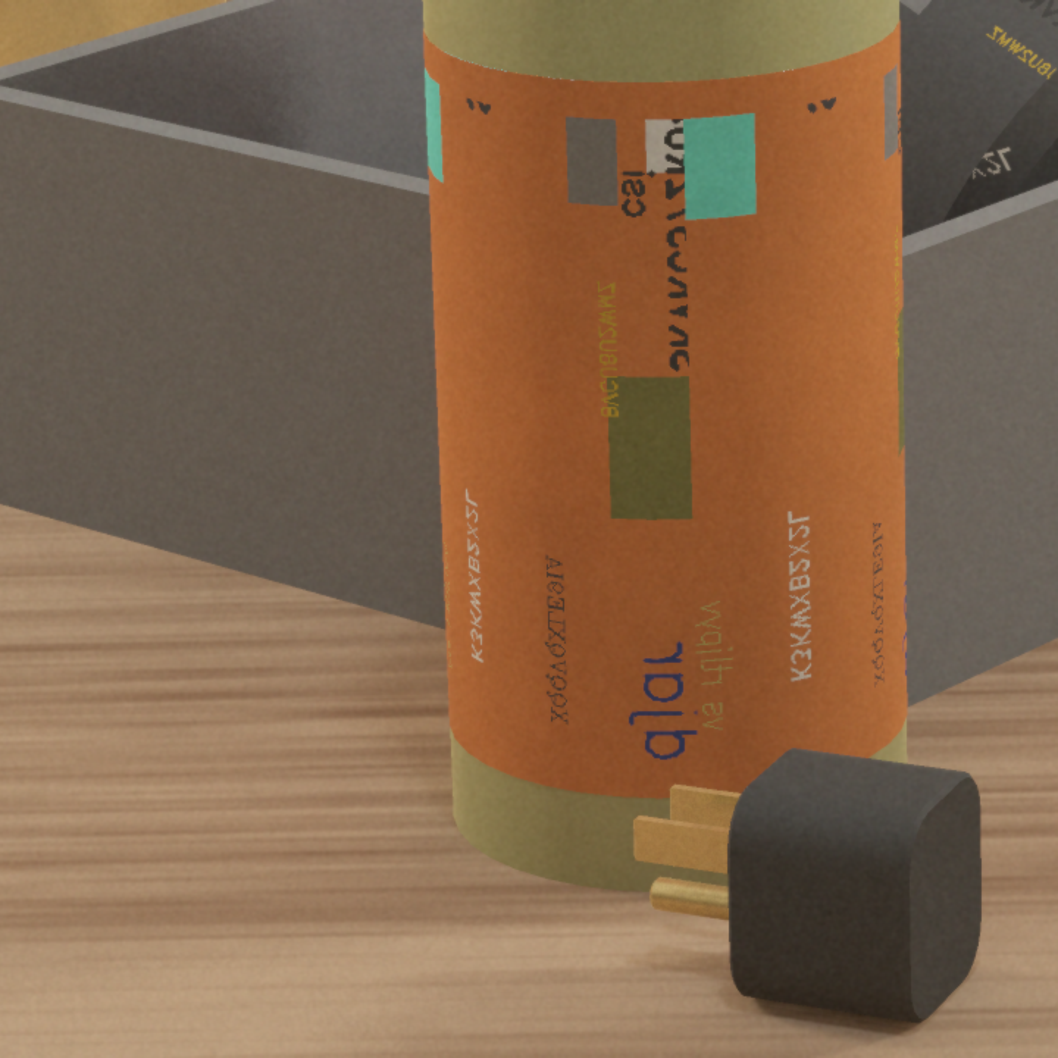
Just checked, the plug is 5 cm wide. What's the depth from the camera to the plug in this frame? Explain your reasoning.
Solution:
Physical size ≈ 5.0 cm (your figure)
Edge pixels: (635, 855), (980, 902)
Size in the image = √((980 - 635)² + (902 - 855)²) = 348 px
Focal length ≈ 5940 px
Distance from the camera = focal length × physical size / size in the image = 5940 × 5.0 / 348 = 85.3 cm
